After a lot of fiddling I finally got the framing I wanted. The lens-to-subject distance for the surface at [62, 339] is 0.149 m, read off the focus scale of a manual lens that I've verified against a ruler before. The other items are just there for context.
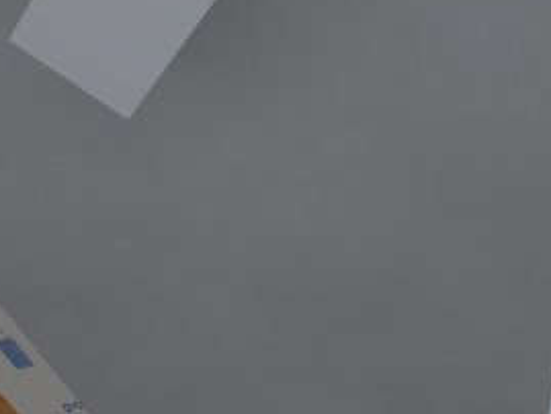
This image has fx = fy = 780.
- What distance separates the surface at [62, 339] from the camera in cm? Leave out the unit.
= 14.9
